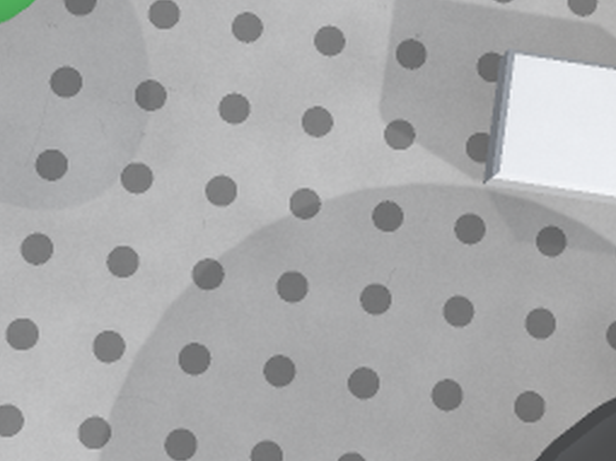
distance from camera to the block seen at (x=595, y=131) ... 354 mm
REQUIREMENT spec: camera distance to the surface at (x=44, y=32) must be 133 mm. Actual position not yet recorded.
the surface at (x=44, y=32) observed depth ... 367 mm
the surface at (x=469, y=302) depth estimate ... 365 mm
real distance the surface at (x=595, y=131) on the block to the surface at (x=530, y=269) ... 37 mm
